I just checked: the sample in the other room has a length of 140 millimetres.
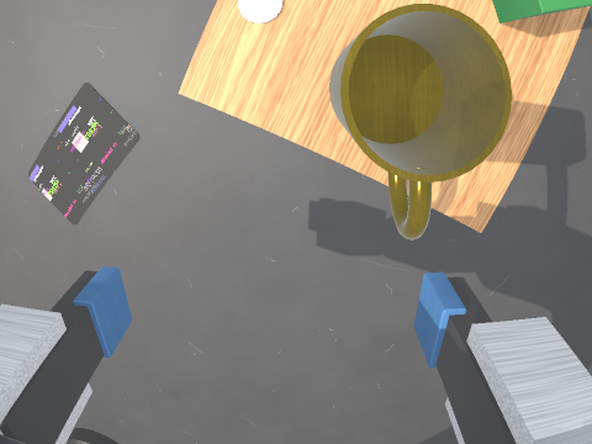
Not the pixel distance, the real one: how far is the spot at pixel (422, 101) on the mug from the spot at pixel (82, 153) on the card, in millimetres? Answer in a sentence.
The Euclidean distance from the spot at pixel (422, 101) on the mug to the spot at pixel (82, 153) on the card measures 214 millimetres.
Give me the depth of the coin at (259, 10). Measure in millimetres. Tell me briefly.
The depth of the coin at (259, 10) is 189 millimetres.
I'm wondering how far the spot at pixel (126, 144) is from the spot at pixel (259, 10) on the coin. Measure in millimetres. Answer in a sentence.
The 3D distance between the spot at pixel (259, 10) on the coin and the spot at pixel (126, 144) comes to 114 millimetres.
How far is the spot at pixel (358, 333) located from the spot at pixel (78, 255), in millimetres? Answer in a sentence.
A straight line from the spot at pixel (358, 333) to the spot at pixel (78, 255) would be 212 millimetres long.
